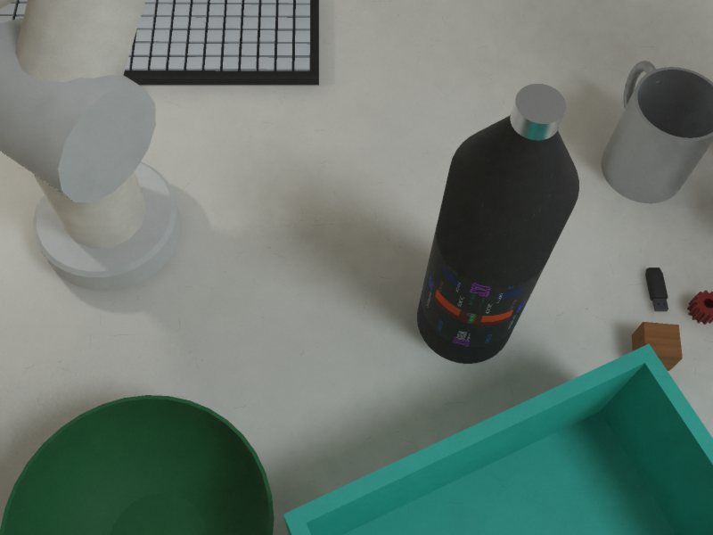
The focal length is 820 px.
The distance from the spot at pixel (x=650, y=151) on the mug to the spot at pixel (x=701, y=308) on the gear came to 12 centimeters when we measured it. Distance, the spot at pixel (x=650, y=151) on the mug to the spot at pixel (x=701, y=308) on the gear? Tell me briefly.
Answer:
It's 12 centimeters.
